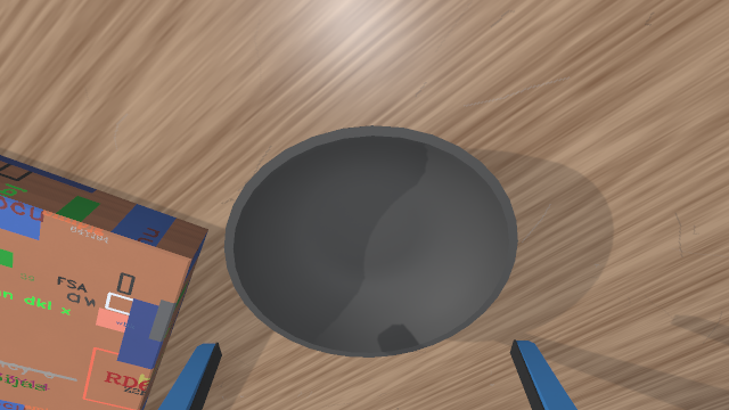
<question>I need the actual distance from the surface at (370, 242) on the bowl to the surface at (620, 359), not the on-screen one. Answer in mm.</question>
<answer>About 160 mm</answer>
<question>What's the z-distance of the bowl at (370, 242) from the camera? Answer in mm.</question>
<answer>About 155 mm</answer>
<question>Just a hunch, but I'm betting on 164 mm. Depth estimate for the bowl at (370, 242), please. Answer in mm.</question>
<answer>About 155 mm</answer>
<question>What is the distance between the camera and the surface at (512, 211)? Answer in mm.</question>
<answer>About 123 mm</answer>
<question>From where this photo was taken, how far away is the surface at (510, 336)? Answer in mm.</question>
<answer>About 194 mm</answer>
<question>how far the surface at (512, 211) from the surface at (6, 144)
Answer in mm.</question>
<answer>About 175 mm</answer>
